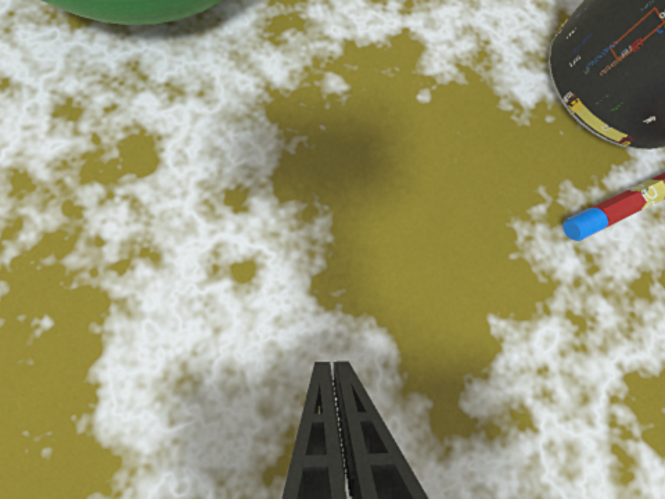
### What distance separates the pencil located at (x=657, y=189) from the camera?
Approx. 6.9 inches.

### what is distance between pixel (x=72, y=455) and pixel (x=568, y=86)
Approx. 9.3 inches.

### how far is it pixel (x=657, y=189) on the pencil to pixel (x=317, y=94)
Approx. 5.7 inches.

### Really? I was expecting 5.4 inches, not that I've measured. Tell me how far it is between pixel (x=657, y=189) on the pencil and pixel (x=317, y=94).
Approx. 5.7 inches.

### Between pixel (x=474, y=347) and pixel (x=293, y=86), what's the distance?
Approx. 5.1 inches.

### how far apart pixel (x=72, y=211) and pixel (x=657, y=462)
Approx. 9.3 inches.

